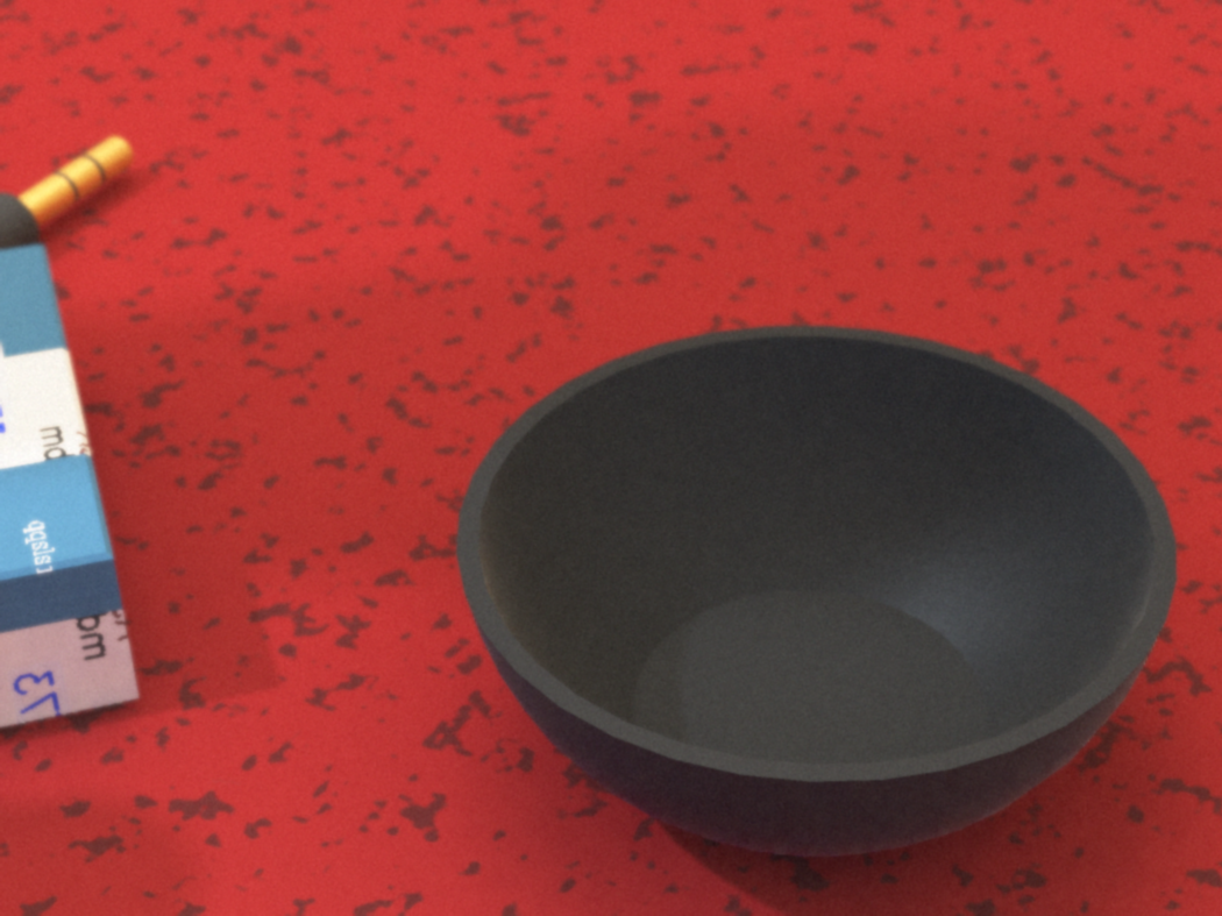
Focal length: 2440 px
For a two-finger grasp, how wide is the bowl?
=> around 95 mm
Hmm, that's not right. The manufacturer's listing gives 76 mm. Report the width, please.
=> 76 mm
